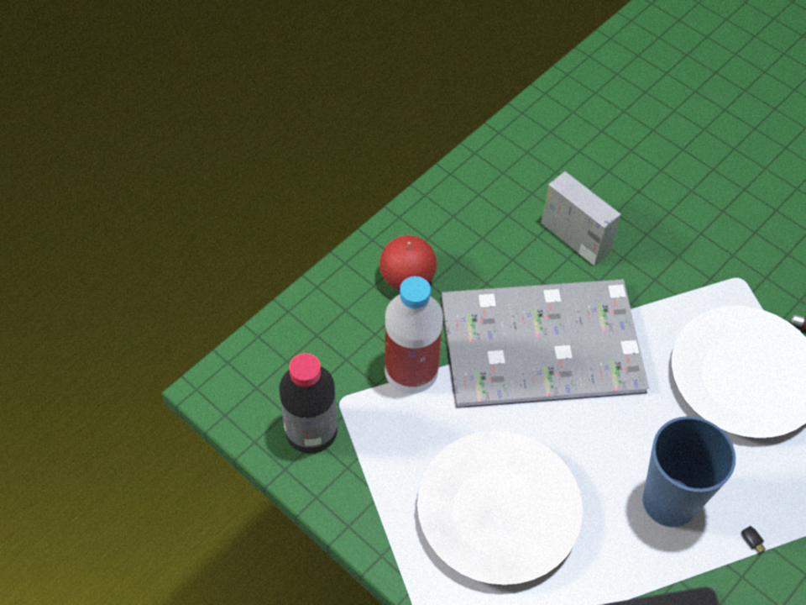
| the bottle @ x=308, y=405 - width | 54 mm |
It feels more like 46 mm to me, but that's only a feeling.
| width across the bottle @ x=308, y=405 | 54 mm |
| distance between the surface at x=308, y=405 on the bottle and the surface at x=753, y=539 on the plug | 470 mm |
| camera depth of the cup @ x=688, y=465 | 1220 mm |
